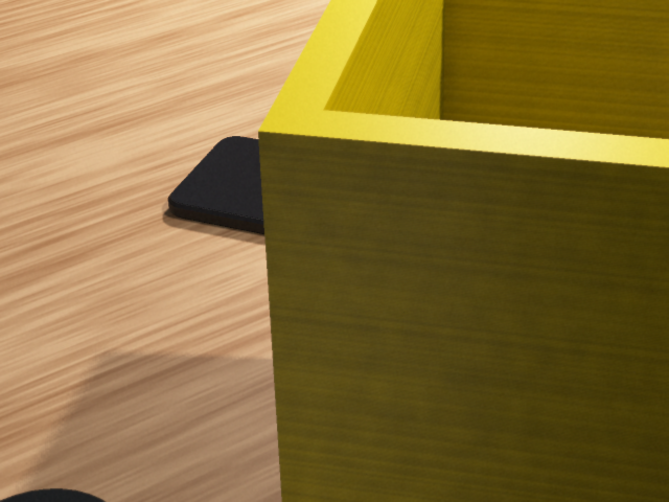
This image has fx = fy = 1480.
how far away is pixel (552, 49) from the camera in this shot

The z-distance from the camera to pixel (552, 49) is 20.1 inches.

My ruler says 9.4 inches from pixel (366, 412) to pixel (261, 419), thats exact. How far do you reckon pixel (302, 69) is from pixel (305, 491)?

The 3D distance between pixel (302, 69) and pixel (305, 491) comes to 4.7 inches.

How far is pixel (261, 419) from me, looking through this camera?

Pixel (261, 419) is at a depth of 24.8 inches.

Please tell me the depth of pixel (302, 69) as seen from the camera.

The camera sees pixel (302, 69) at a depth of 15.1 inches.

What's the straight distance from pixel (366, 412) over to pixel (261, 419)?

The straight-line distance between pixel (366, 412) and pixel (261, 419) is 9.4 inches.

